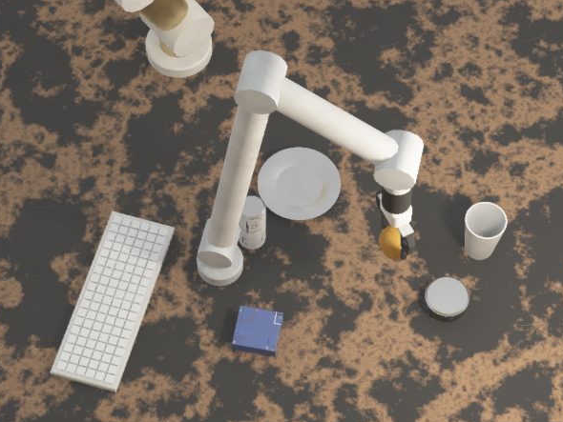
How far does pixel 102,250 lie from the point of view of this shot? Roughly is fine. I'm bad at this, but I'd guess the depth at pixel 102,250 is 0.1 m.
3.1 m
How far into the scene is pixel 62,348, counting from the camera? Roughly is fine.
3 m
